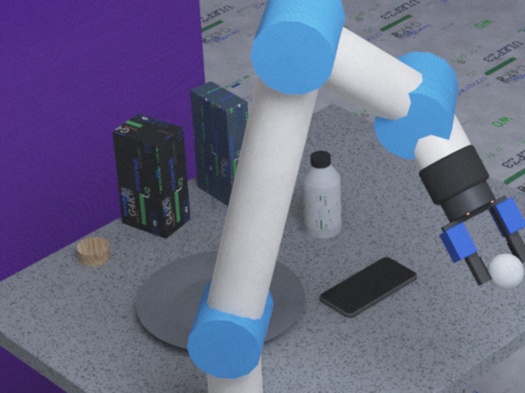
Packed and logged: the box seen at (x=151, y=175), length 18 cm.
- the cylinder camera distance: 256 cm.
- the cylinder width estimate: 5 cm.
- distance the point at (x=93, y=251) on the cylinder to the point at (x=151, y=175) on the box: 14 cm.
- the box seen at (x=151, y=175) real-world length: 18 cm.
